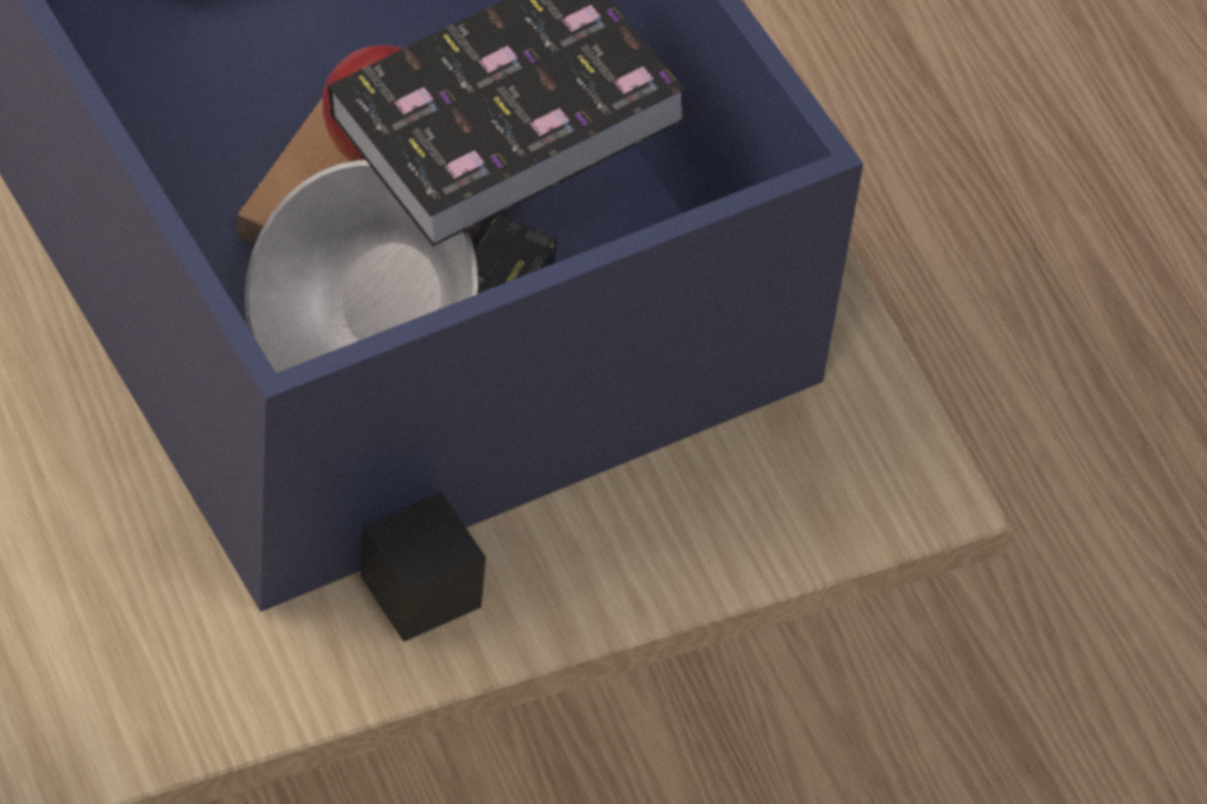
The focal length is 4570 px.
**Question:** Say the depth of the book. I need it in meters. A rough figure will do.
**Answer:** 2.8m.

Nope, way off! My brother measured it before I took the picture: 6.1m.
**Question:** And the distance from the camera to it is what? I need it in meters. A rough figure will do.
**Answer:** 6.1m.

